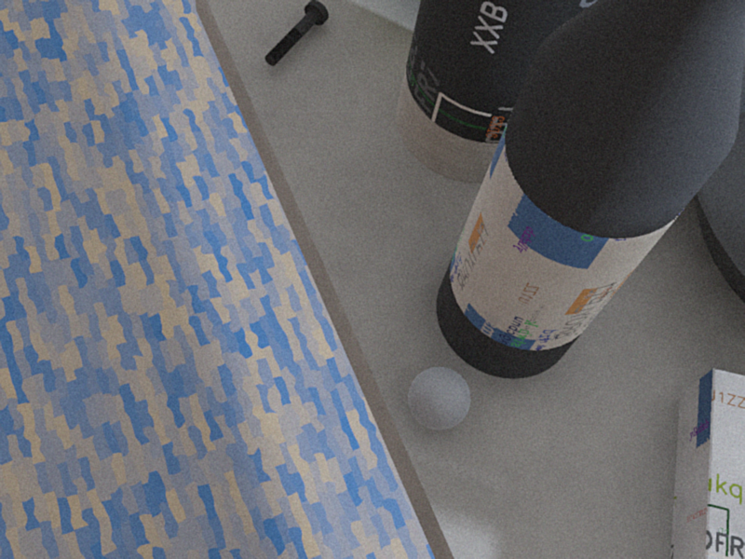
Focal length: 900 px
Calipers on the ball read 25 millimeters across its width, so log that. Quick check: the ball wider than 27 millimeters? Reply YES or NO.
NO.
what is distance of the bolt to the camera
461 millimeters.
